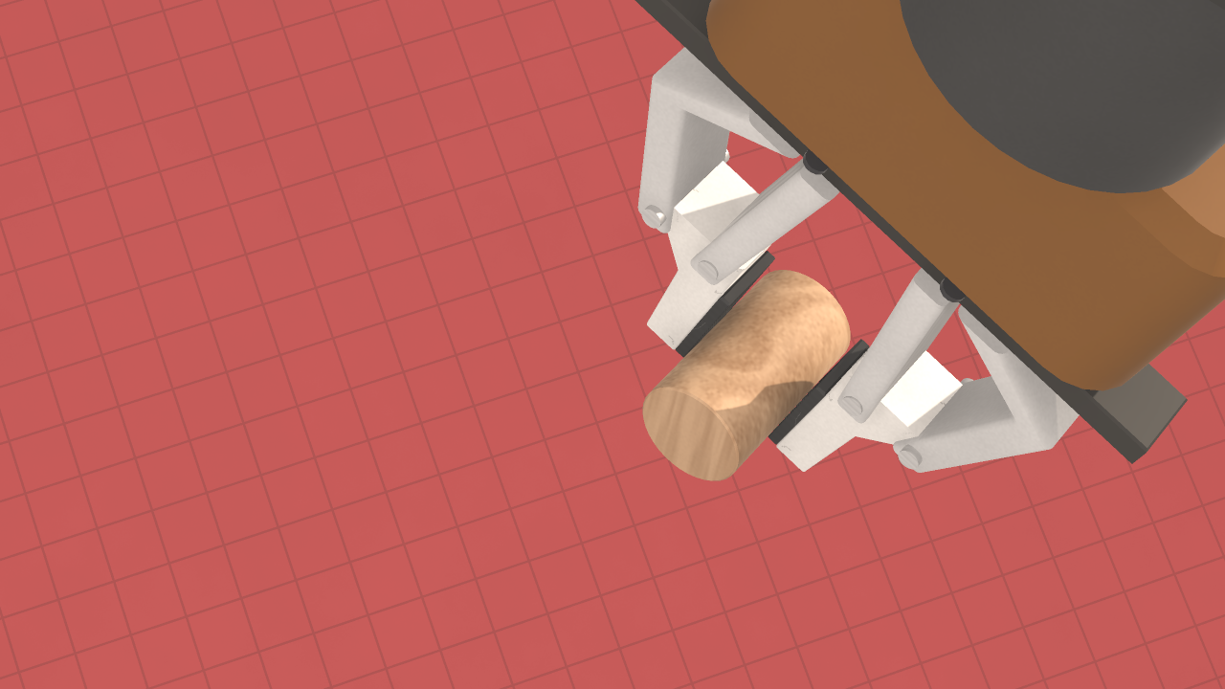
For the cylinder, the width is 2.3 cm.
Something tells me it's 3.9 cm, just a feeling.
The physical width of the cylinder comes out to 2.3 cm.
